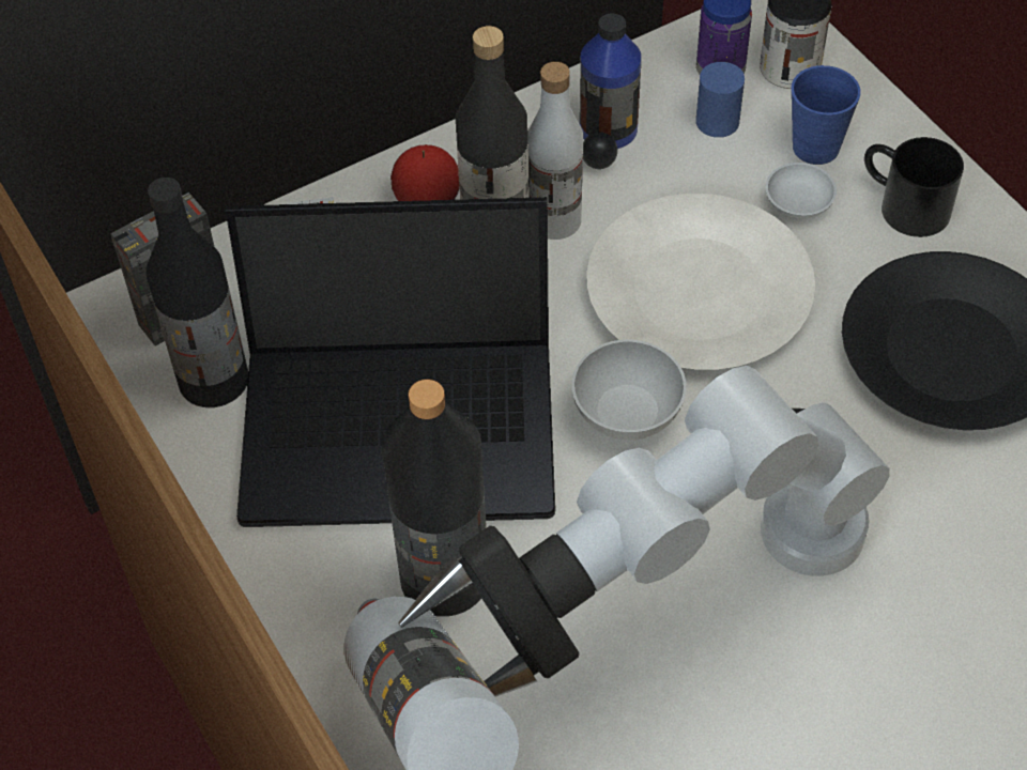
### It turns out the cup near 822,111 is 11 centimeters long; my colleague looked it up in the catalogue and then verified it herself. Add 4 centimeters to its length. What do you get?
15 centimeters

